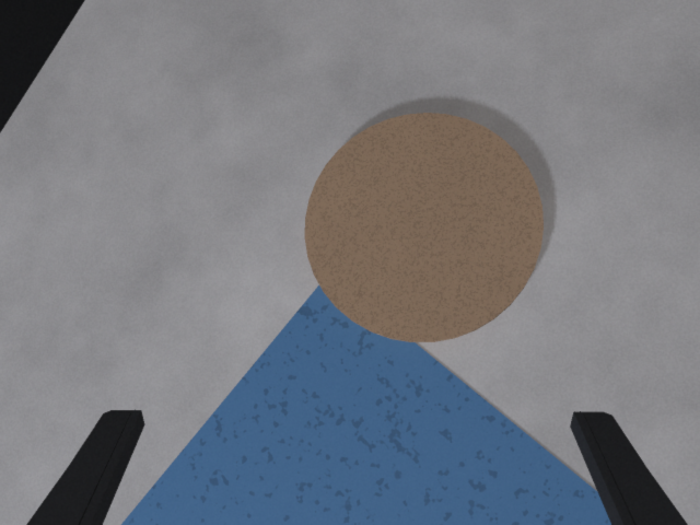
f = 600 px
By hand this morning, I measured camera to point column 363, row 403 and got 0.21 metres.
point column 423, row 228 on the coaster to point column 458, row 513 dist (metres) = 0.1
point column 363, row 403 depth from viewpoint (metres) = 0.21
